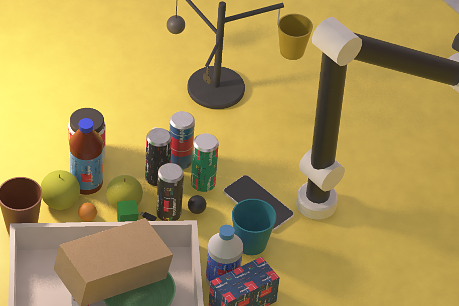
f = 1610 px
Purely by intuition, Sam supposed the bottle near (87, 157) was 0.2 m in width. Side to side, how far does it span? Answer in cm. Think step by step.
Distance ≈ 334.2 cm
Edges: (69, 156), (102, 156)
Apparent span = 102 - 69 = 33 px
Real span = distance · apparent span / focal length = 334.2 · 33 / 1610 = 6.9 cm
